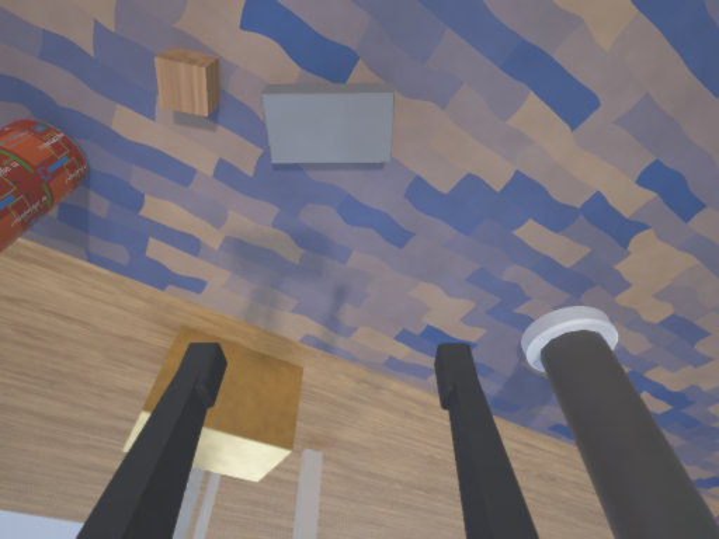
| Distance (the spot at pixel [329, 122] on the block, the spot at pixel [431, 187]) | 4 inches |
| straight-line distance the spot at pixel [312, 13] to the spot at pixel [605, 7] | 7 inches |
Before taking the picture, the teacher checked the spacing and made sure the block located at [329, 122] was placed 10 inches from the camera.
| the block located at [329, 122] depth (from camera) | 10 inches |
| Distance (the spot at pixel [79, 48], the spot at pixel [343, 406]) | 86 inches |
